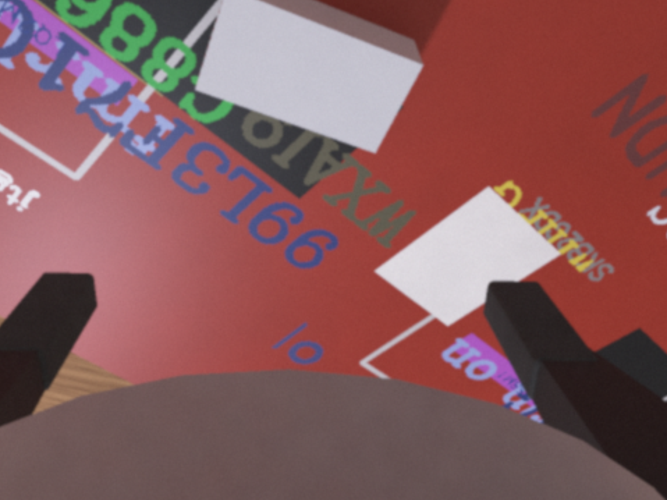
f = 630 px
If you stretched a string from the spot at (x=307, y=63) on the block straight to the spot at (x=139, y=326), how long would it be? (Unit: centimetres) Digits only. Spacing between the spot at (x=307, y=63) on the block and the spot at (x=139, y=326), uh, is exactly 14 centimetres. 14
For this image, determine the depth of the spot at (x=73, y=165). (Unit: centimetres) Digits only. 20
